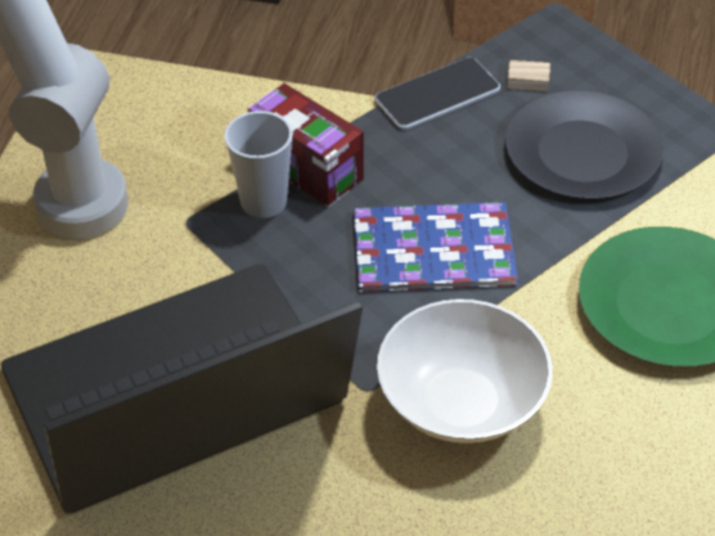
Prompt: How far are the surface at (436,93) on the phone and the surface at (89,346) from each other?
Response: 2 feet.

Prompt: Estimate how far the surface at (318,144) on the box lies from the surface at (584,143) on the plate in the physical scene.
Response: 1 foot.

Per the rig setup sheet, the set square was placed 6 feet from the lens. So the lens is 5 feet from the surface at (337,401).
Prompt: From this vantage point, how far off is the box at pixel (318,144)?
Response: 5 feet.

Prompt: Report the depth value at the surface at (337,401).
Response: 5 feet.

